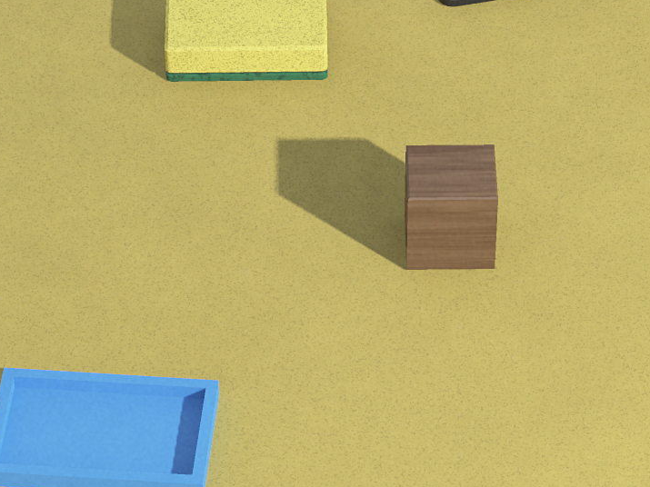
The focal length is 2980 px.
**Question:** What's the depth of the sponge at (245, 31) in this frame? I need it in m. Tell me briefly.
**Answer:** Looks like 1.81 meters.

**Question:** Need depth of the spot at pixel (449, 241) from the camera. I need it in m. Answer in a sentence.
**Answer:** Its depth is about 1.69 meters.

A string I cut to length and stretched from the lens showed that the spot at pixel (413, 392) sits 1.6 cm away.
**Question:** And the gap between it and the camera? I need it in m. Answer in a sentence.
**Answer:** About 1.64 meters, going by the photo. Is 1.6 cm a typo?

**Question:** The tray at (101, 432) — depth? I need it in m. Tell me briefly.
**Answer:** 1.61 meters.

